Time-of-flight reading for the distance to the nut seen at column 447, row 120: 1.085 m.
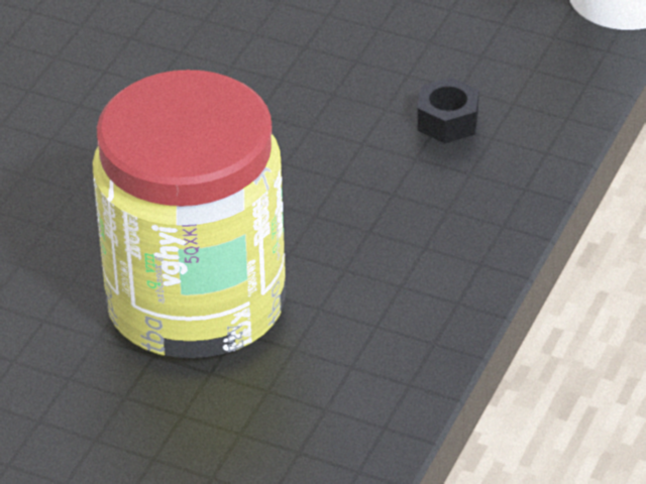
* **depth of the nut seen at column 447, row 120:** 1.085 m.
